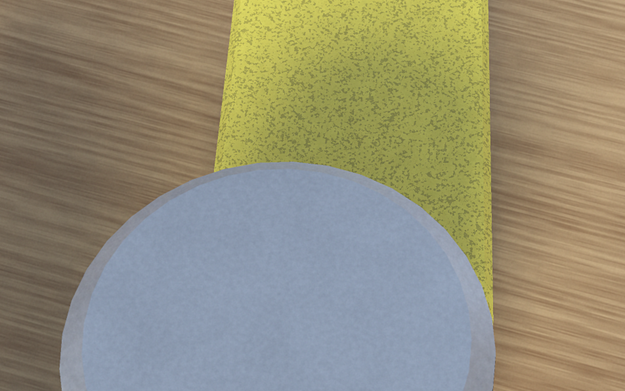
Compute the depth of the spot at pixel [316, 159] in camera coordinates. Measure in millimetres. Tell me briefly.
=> Close to 305 mm.
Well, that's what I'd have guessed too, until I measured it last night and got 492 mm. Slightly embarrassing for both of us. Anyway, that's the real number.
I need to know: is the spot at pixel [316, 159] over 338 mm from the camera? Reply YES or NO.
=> YES
